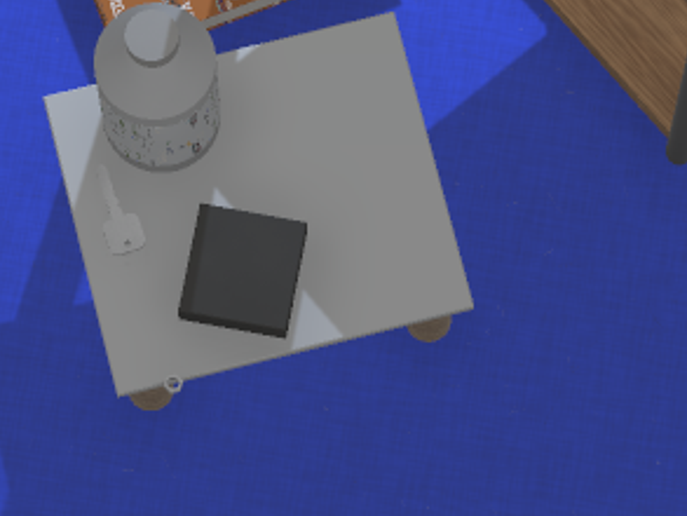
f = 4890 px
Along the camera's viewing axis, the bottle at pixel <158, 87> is 274 cm out.
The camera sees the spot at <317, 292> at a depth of 284 cm.
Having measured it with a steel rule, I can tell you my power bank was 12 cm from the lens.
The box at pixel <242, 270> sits 283 cm from the camera.
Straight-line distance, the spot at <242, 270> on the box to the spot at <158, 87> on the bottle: 14 cm.
